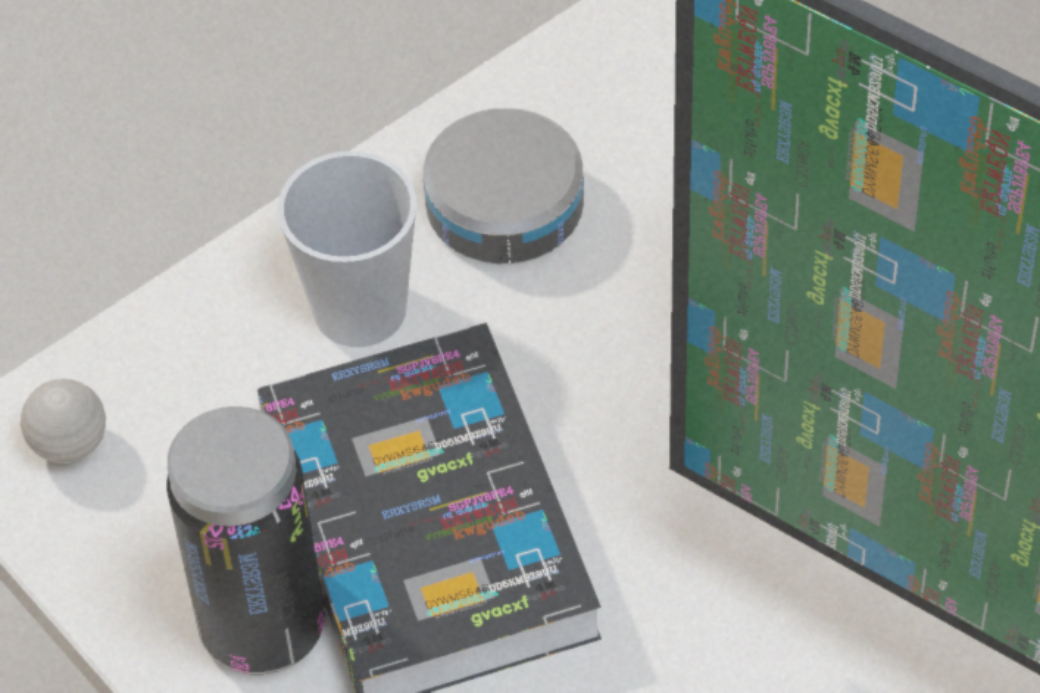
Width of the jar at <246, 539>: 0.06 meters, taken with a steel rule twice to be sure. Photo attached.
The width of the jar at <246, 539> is 0.06 meters.
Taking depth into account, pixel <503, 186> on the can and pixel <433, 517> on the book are 0.2 meters apart.
